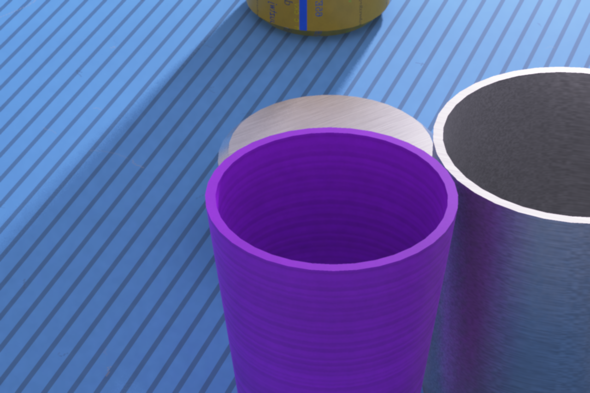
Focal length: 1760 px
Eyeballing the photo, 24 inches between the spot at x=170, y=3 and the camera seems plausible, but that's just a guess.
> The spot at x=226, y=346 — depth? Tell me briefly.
24.3 inches or so.
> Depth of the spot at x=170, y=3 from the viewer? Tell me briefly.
Looks like 32.5 inches.
